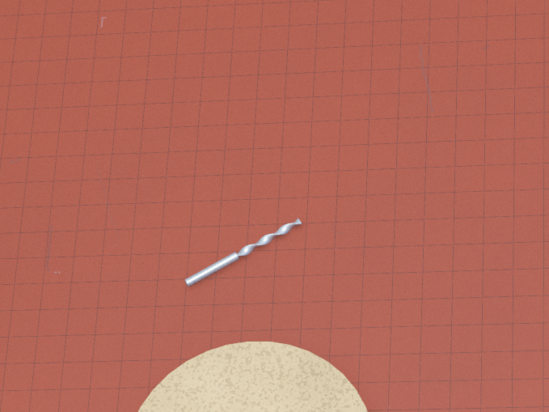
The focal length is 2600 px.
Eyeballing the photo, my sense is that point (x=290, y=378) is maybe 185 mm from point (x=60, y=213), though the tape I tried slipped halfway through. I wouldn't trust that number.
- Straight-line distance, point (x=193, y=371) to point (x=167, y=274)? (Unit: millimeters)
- Roughly 48 mm.
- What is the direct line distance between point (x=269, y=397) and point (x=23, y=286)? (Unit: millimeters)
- About 118 mm.
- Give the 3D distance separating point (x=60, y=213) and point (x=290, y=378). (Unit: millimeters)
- Somewhere around 128 mm.
